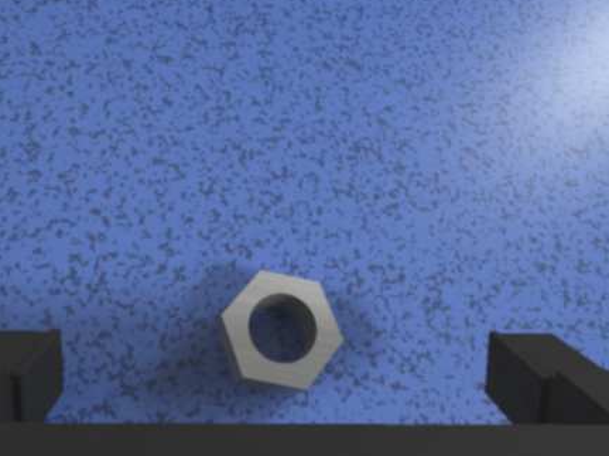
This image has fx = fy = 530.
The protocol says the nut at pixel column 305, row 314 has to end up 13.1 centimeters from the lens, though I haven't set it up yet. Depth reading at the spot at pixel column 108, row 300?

around 16.7 centimeters

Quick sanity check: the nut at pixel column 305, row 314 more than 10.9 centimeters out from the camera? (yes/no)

yes

